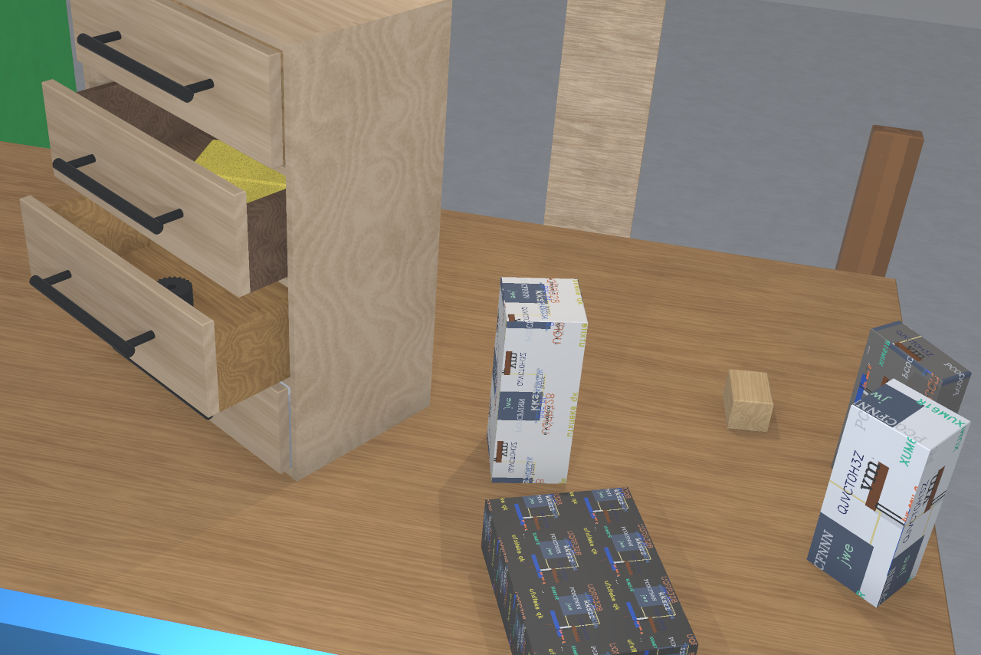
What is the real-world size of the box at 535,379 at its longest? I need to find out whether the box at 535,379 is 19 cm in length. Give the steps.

Distance from the camera ~ 120.4 cm
Endpoints: (528, 482), (546, 278)
Size in the image = sqrt((546 - 528)**2 + (482 - 278)**2) = 205 px
Focal length ~ 1260 px
True size = distance from the camera * size in the image / focal length = 120.4 * 205 / 1260 = 19.6 cm
